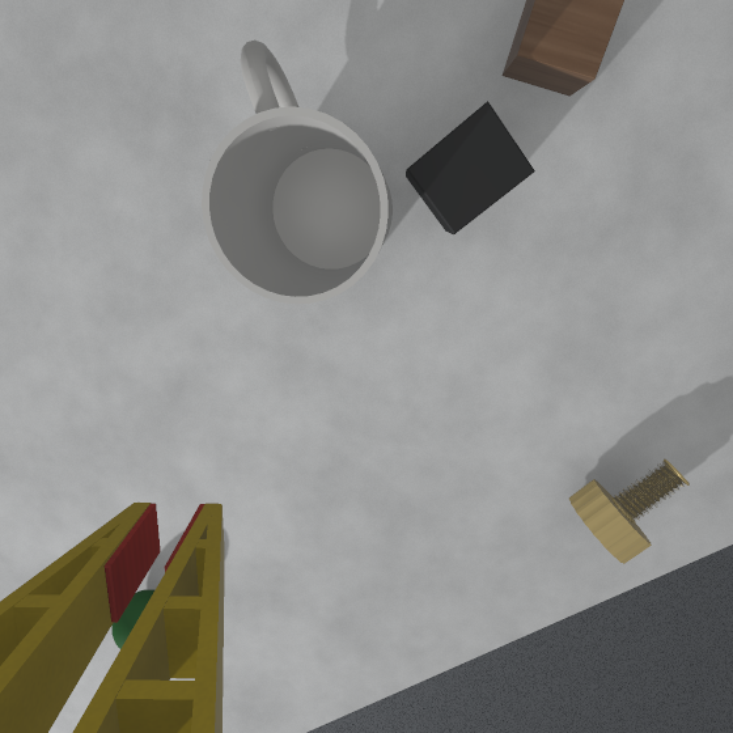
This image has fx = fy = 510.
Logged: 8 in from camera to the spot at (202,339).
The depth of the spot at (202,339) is 8 in.
